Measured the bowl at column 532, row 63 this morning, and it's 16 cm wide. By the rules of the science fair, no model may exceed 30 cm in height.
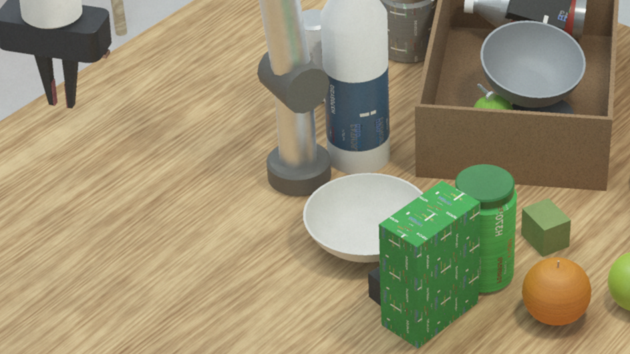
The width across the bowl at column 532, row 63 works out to 16 cm.
